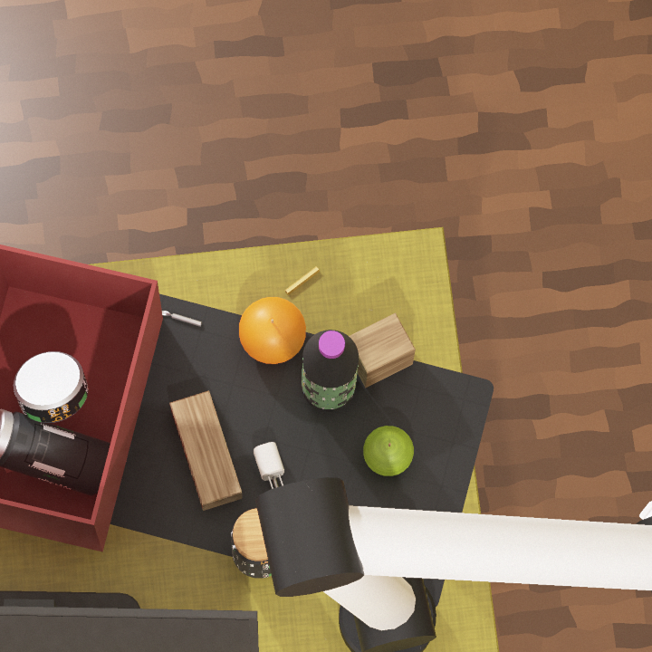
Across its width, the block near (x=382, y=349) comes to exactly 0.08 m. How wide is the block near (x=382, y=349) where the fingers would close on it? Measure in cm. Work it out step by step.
Real span = 8.0 cm, as given
There's nothing to calculate: the width is 8.0 cm.
